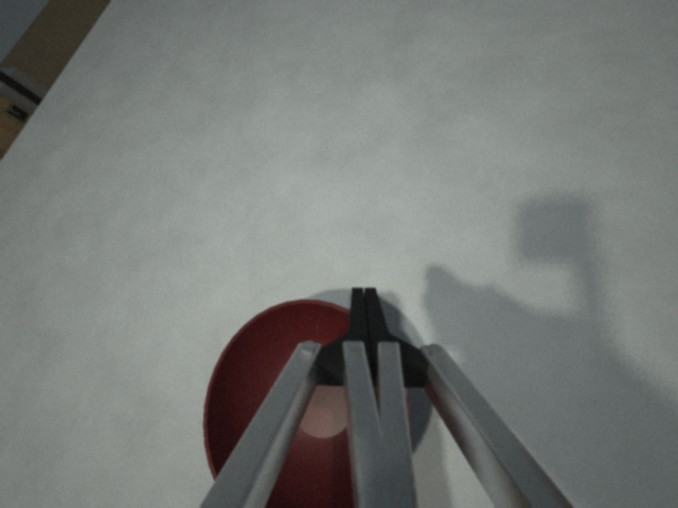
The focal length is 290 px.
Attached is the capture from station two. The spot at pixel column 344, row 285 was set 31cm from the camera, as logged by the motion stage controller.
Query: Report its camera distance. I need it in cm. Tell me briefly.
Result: The camera is separated from the spot at pixel column 344, row 285 by 31cm.
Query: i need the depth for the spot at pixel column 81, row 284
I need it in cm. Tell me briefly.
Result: The distance between the lens and the spot at pixel column 81, row 284 is 41cm.
